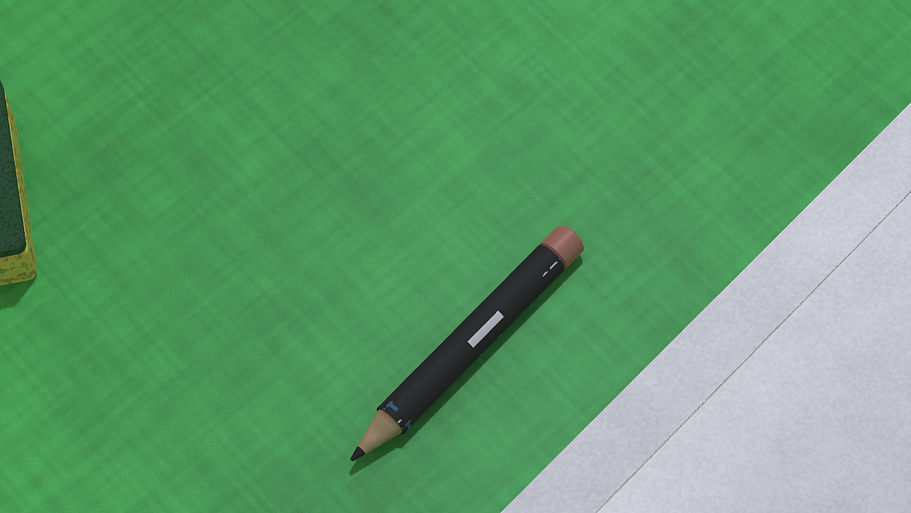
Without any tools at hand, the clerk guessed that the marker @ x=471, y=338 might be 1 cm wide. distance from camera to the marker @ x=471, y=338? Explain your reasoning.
True size: about 1.2 cm
Opposite edges: (451, 334), (476, 359)
Apparent size = sqrt((476 - 451)^2 + (359 - 334)^2) = 35 px
Focal length: about 2120 px
Depth = focal length * true size / apparent size = 2120 * 1.2 / 35 = 72.7 cm
